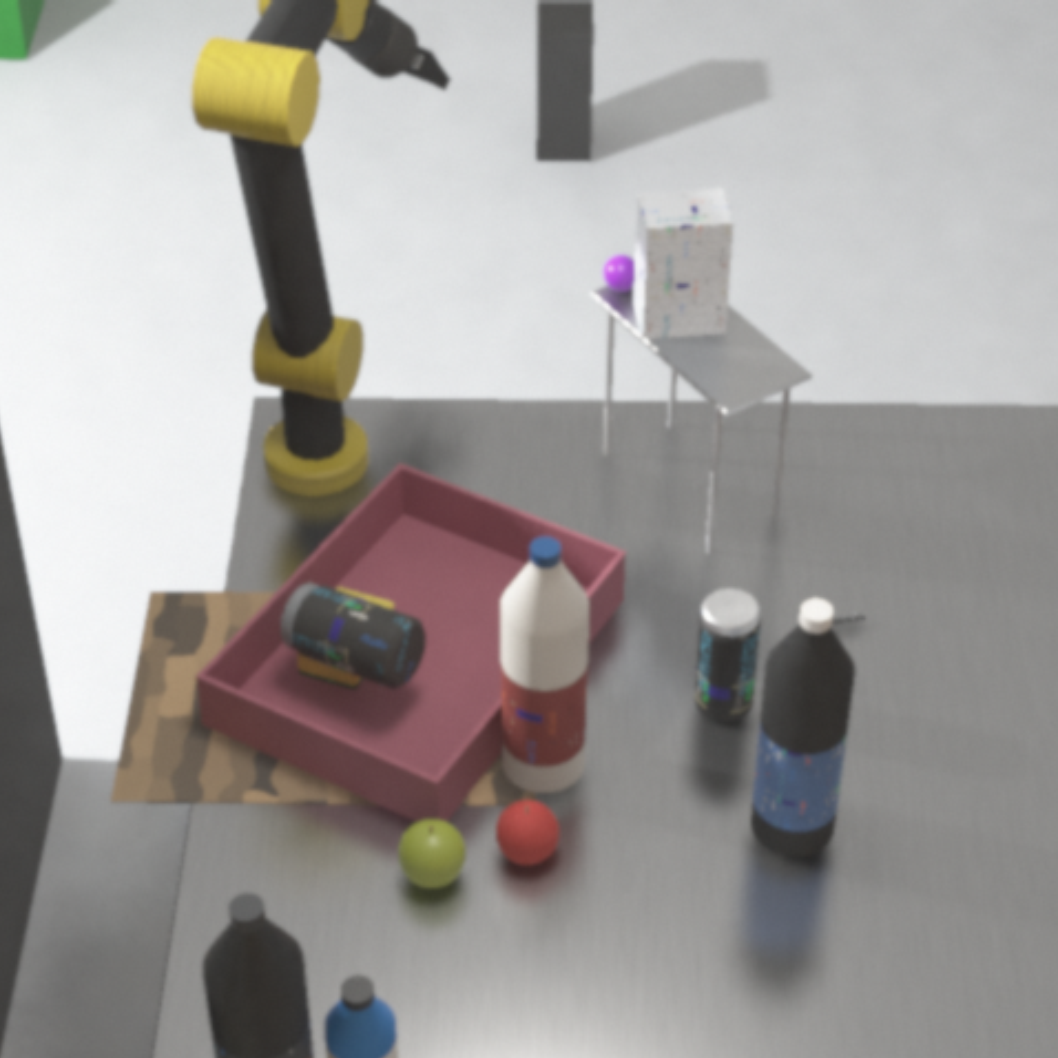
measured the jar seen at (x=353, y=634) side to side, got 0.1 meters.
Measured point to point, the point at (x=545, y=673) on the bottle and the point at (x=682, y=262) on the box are 0.68 meters apart.
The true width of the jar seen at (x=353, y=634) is 0.1 meters.
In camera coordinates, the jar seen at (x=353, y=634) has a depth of 3.29 meters.
